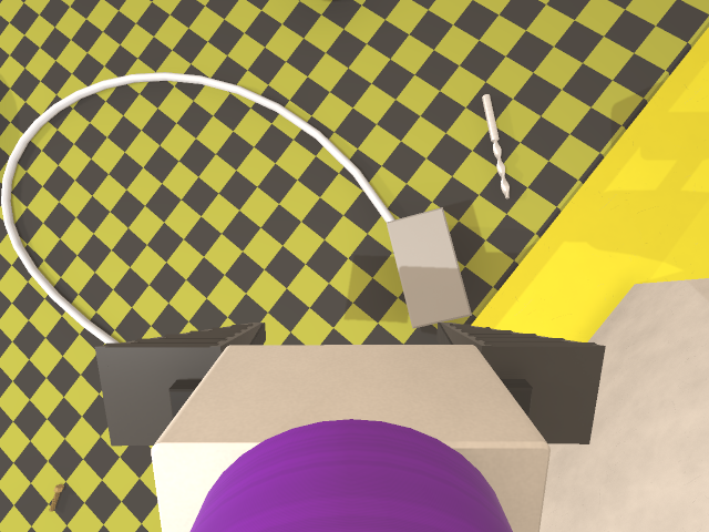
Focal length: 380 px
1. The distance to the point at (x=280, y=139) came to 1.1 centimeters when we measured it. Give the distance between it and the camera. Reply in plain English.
Roughly 25.8 centimeters. The 1.1 centimeters figure must have the wrong number or unit.
